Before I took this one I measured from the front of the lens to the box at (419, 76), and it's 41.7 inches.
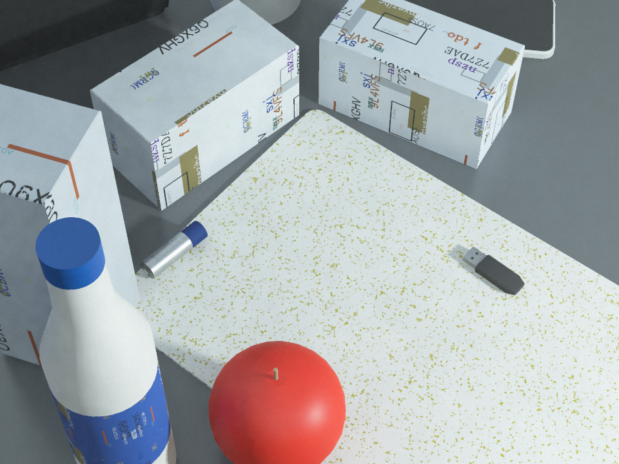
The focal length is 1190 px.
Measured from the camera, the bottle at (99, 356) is 29.9 inches away.
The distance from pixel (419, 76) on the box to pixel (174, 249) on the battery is 10.5 inches.
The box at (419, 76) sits 41.7 inches from the camera.
